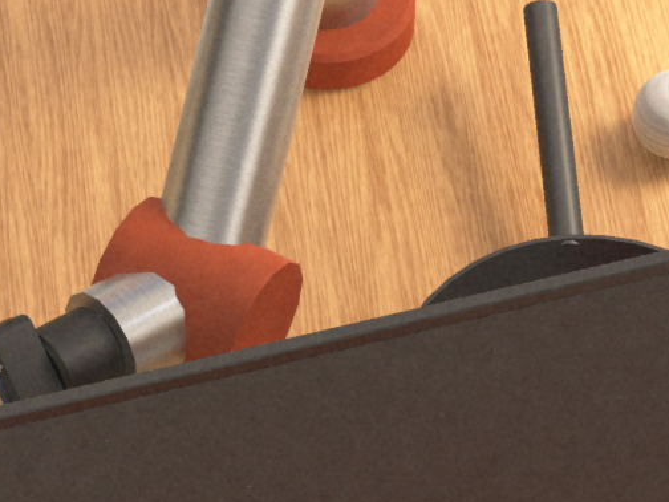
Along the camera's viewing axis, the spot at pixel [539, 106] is 238 centimetres out.
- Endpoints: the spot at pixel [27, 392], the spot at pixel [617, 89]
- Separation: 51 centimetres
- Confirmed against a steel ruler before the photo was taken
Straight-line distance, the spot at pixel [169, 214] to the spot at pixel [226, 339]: 9 centimetres.
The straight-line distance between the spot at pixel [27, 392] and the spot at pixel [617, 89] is 51 centimetres.
